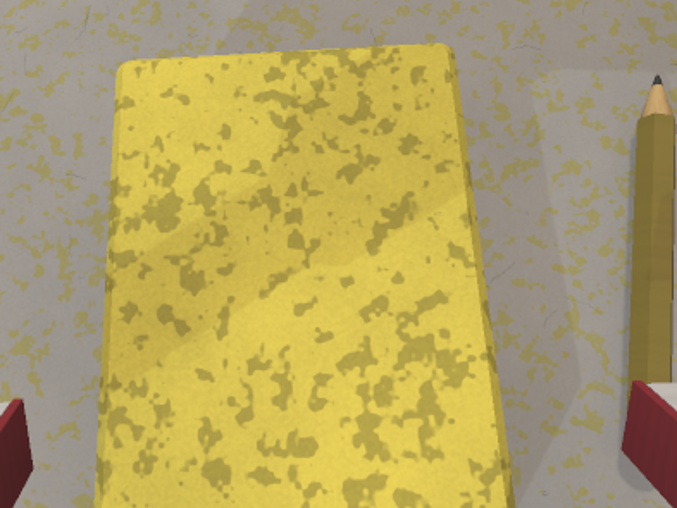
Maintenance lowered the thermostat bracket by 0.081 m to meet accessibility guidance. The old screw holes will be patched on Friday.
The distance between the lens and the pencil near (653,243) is 0.154 m.
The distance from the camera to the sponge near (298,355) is 0.116 m.
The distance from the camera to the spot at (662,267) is 0.153 m.
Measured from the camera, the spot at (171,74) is 0.134 m away.
